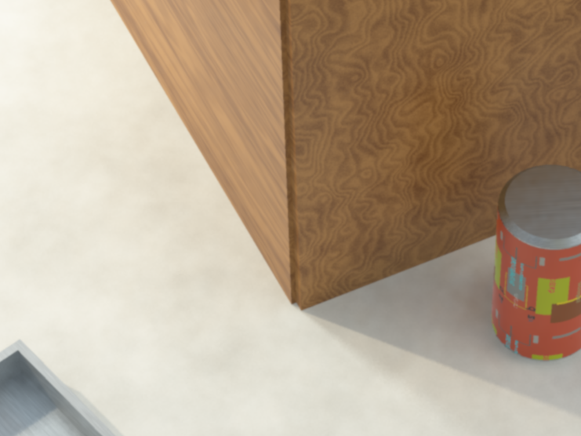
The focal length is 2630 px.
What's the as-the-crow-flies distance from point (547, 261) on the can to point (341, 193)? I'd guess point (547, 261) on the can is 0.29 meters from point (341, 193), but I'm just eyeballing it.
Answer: Around 0.14 meters
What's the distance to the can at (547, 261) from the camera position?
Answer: Around 1.58 meters
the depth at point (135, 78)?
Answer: Around 1.83 meters
